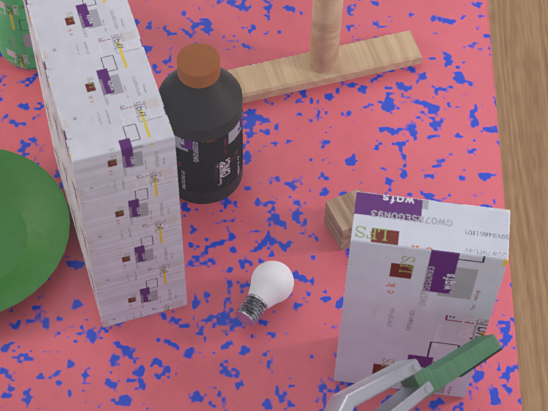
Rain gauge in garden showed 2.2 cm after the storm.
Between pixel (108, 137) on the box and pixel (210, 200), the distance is 22.9 cm.
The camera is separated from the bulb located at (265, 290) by 95.3 cm.
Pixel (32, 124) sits 106.2 cm from the camera.
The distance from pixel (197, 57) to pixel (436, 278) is 24.1 cm.
